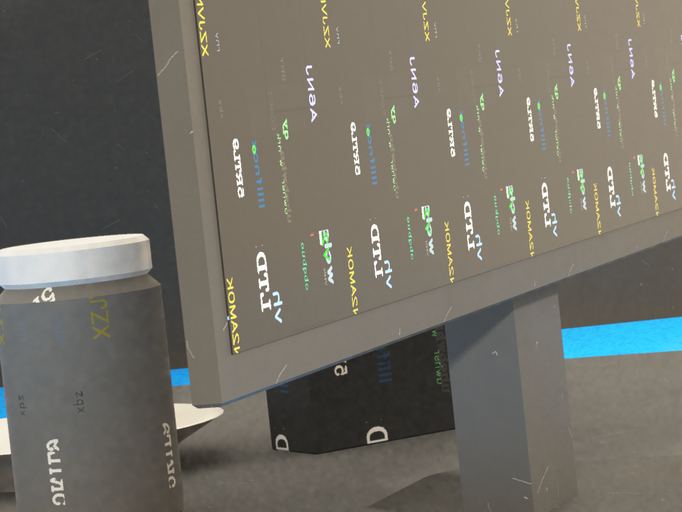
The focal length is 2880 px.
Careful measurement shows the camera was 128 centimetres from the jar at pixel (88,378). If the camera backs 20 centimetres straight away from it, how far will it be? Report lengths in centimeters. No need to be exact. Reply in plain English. That would be 148 centimetres.
